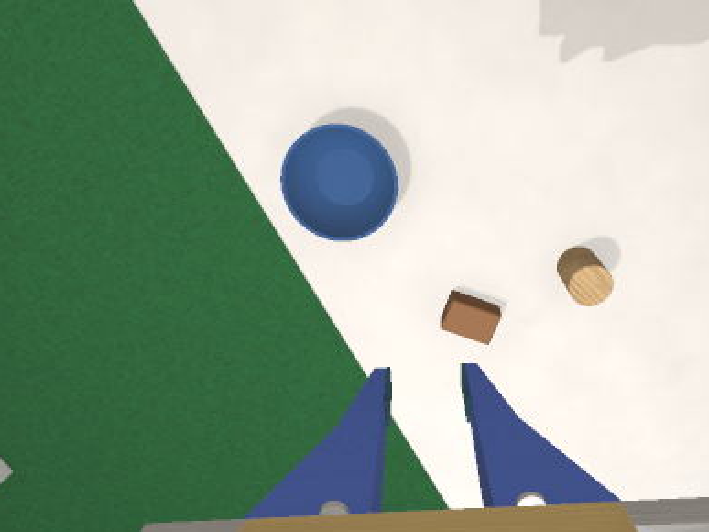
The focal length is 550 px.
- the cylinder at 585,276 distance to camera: 411 millimeters
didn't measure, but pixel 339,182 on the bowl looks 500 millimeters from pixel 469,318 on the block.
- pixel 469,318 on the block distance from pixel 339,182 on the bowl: 158 millimeters
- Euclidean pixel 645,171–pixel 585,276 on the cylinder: 102 millimeters
